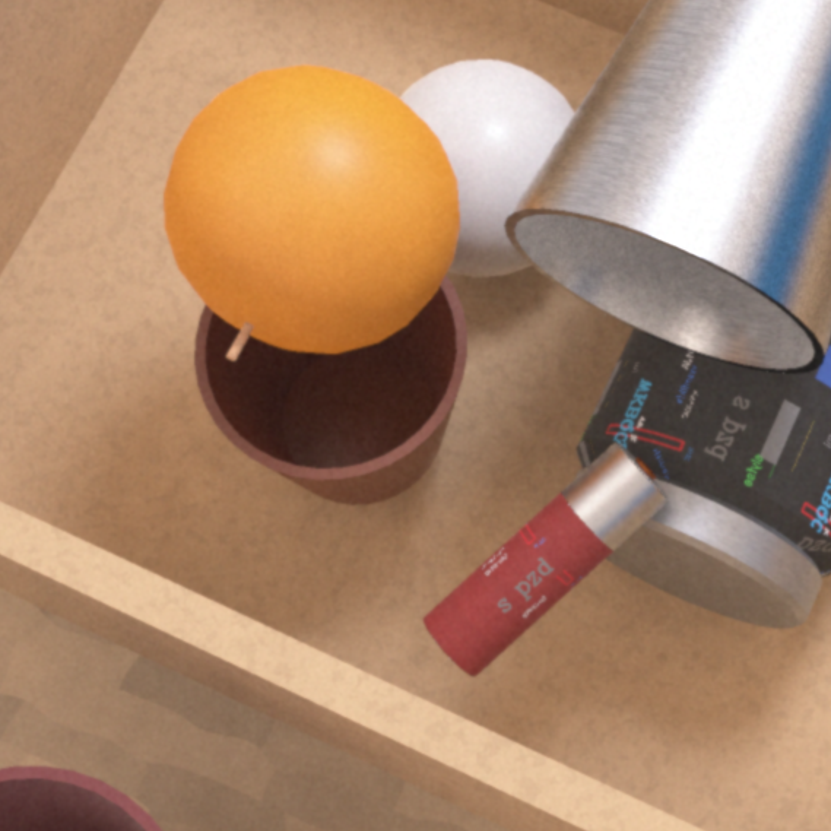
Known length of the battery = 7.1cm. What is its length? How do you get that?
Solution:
Real size = 7.1 cm (given)
So the length is 7.1 cm.
